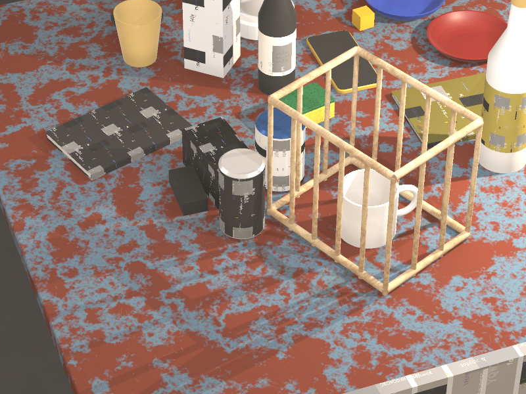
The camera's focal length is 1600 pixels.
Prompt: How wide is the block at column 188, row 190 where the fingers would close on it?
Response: 4 centimeters

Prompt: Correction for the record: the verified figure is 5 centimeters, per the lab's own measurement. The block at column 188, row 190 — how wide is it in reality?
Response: 5 centimeters

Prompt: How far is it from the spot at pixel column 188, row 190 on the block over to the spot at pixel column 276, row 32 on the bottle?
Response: 36 centimeters

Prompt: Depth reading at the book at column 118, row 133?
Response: 288 centimeters

